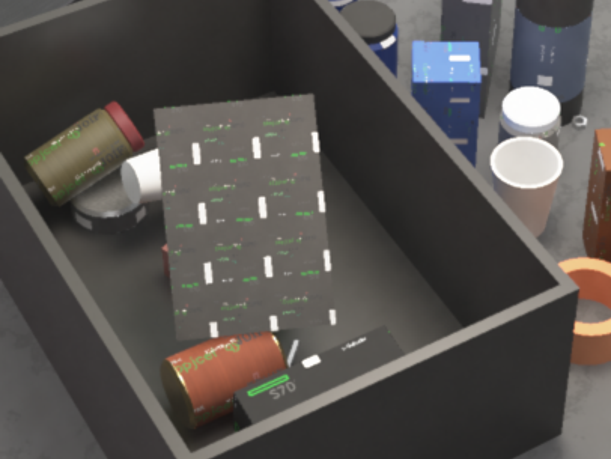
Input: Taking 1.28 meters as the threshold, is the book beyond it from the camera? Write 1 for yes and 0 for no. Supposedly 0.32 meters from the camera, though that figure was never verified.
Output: 1.
